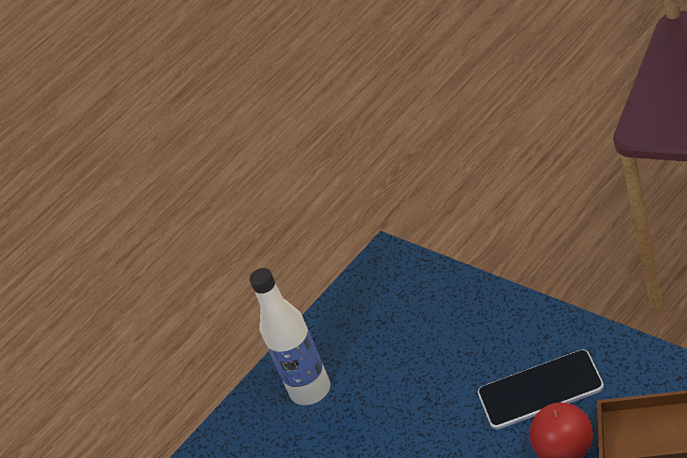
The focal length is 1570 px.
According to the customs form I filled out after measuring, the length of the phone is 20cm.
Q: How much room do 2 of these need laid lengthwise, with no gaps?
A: 40cm.
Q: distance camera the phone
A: 263cm.
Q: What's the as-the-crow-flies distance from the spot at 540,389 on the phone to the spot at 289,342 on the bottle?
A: 43cm.
